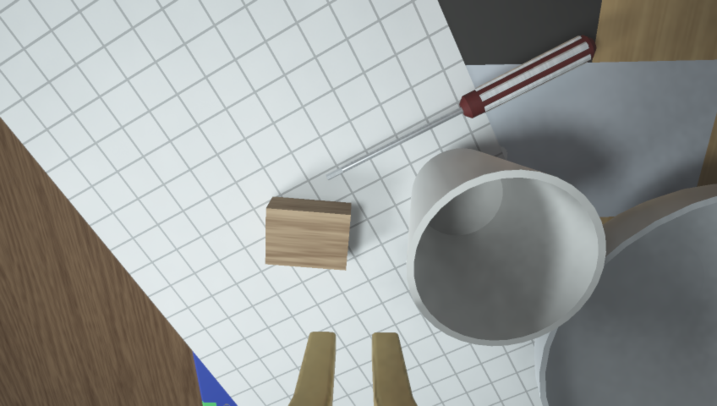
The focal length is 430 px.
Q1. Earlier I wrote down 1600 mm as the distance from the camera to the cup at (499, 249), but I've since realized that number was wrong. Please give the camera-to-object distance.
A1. Roughly 234 mm.

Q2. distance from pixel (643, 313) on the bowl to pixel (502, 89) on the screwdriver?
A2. That's roughly 182 mm.

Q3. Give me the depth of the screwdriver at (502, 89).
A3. Depth: 218 mm.

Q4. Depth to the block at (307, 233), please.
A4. 240 mm or so.

